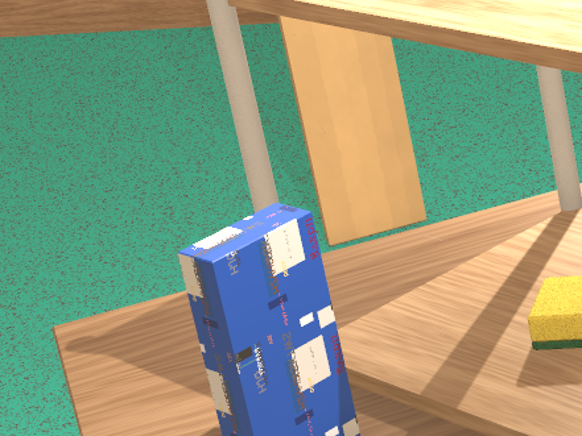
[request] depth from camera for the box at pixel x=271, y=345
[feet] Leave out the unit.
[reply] 5
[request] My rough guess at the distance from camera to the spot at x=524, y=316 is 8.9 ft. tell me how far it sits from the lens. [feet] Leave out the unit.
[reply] 5.5
